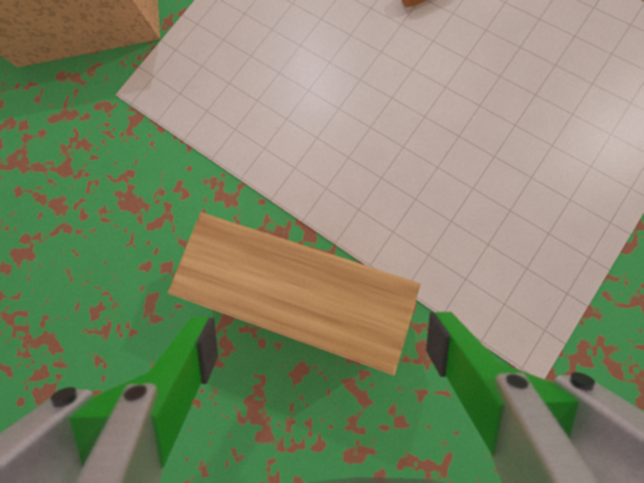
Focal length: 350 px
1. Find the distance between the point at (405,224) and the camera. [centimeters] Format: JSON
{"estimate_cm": 21.1}
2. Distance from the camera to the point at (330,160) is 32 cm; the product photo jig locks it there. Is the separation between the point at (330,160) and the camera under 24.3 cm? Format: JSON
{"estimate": false}
